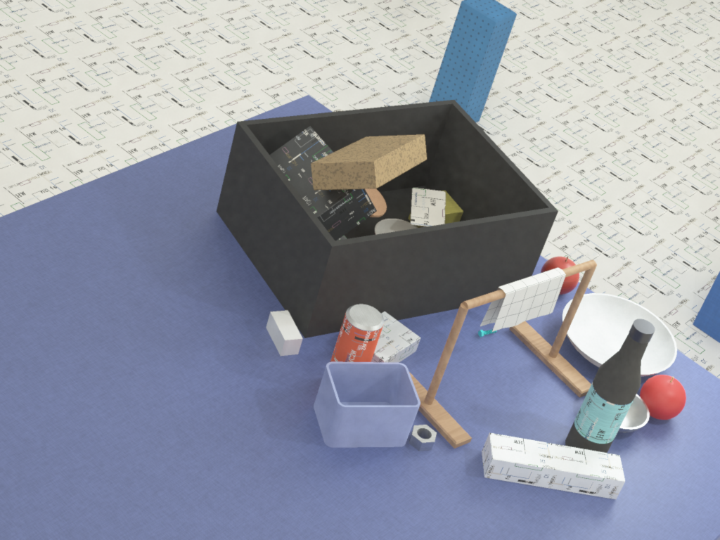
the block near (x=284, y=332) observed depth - 204 centimetres
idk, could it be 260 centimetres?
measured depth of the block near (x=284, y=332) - 204 centimetres
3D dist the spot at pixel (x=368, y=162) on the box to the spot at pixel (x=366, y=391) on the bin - 32 centimetres
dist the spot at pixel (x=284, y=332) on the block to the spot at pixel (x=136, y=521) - 39 centimetres
